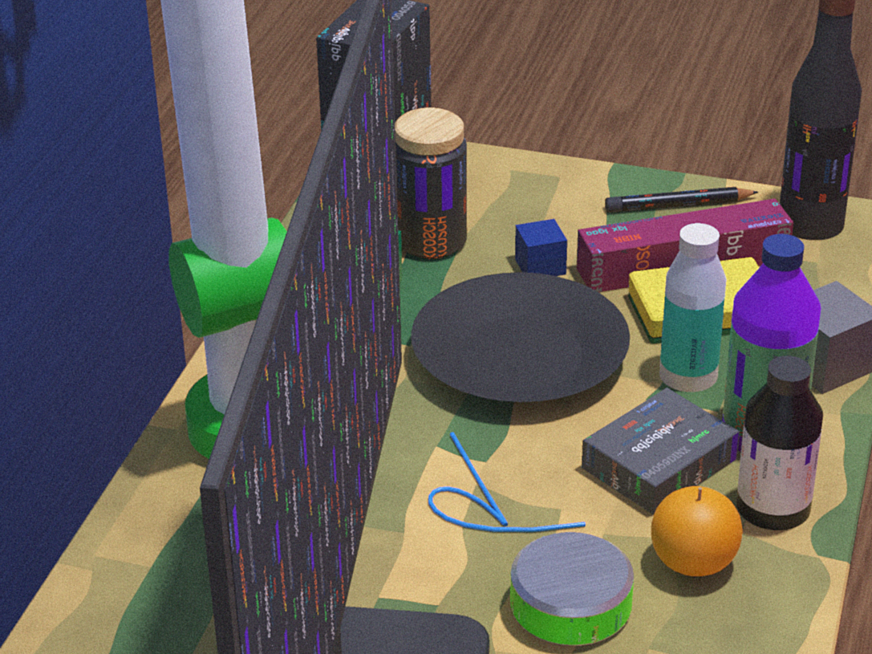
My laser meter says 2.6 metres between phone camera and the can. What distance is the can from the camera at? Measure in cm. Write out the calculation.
Distance from the camera ≈ 260.0 cm (given)
No estimate is needed, so the answer is 260.0 cm.
